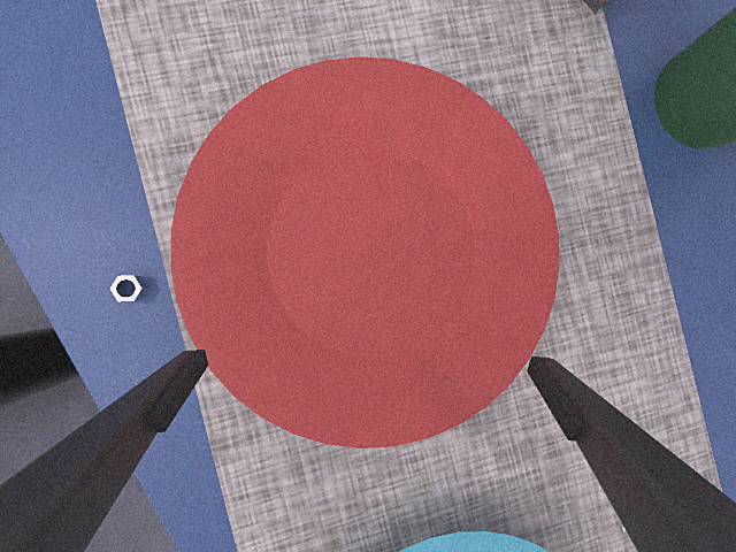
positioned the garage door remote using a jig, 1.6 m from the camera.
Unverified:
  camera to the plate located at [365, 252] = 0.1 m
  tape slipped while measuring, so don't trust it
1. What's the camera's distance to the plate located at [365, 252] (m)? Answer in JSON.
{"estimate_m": 0.178}
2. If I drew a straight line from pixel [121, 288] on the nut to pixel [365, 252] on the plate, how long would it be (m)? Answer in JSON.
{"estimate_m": 0.125}
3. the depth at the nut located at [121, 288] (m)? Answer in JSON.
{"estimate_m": 0.168}
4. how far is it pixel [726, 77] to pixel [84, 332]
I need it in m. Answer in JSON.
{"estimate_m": 0.347}
